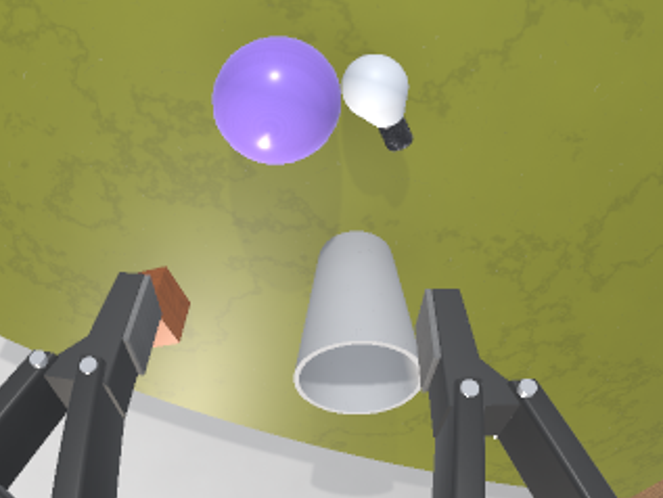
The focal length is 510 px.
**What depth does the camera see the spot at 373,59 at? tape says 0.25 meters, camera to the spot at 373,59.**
0.25 meters

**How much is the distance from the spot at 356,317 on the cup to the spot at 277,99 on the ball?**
around 0.126 meters

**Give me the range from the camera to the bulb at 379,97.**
around 0.25 meters

